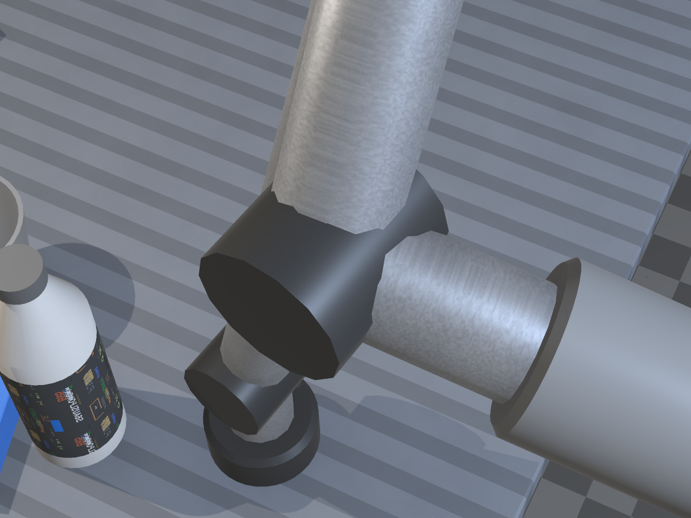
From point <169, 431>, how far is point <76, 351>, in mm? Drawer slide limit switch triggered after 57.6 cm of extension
131 mm
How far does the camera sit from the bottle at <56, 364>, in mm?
743 mm
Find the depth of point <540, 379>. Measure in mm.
398 mm
